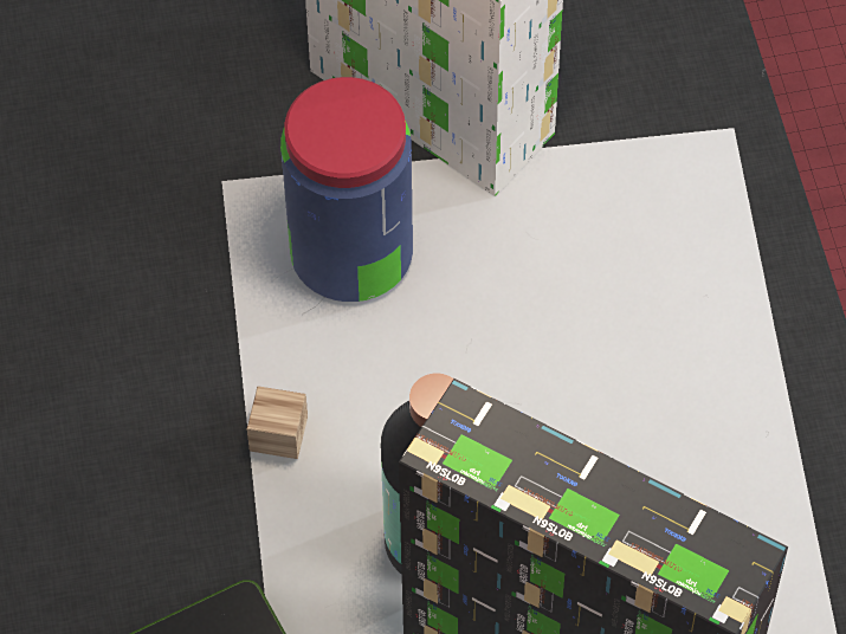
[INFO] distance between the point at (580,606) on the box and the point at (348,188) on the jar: 0.36 m
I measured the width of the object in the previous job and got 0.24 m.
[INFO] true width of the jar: 0.08 m
